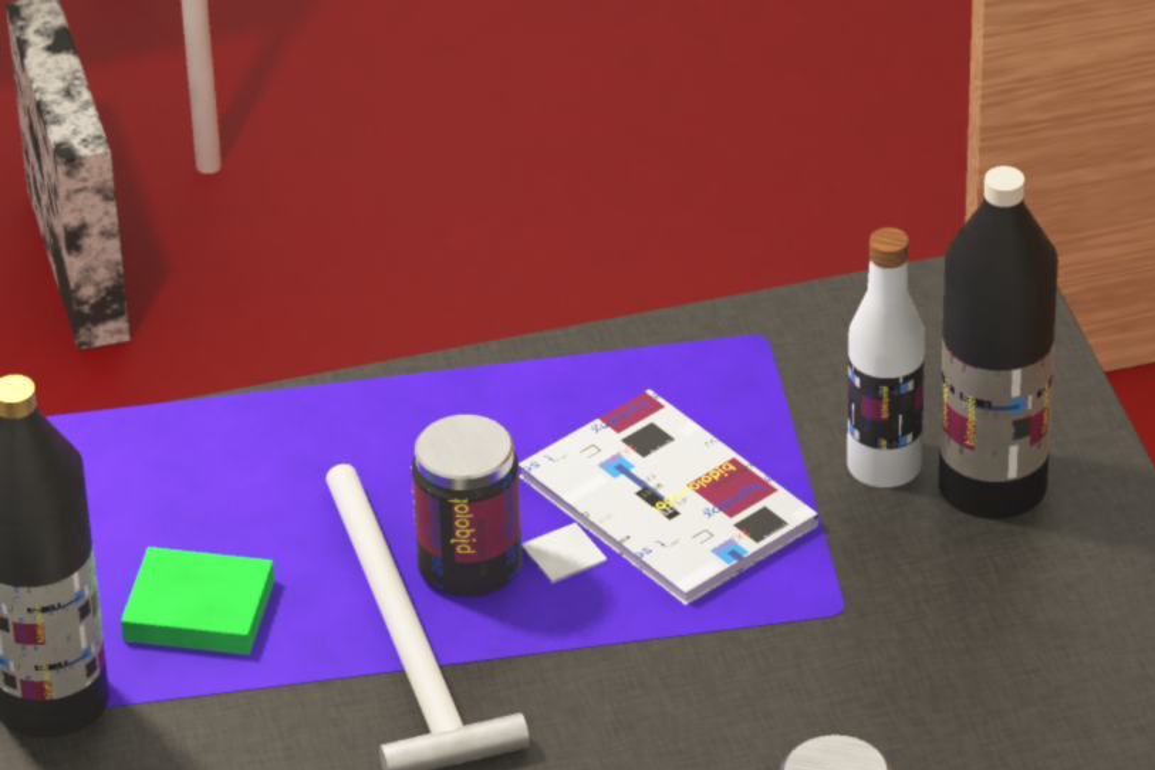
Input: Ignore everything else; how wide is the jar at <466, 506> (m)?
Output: about 0.08 meters
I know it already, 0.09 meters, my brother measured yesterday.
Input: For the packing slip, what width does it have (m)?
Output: 0.09 meters
